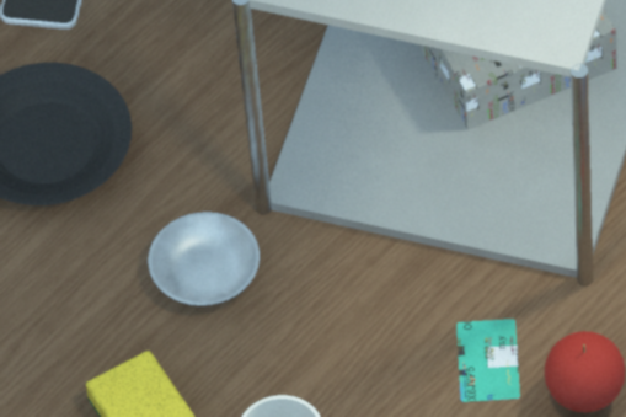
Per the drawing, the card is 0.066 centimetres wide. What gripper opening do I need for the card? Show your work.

0.066 centimetres can't be right, so I'll go by the picture.
Distance ≈ 518.3 cm
Edges: (459, 362), (517, 358)
Span in pixels = √((517 - 459)² + (362 - 358)²) = 58 px
Focal length ≈ 5680 px
Physical span = distance × span in pixels / focal length = 518.3 × 58 / 5680 = 5.3 cm
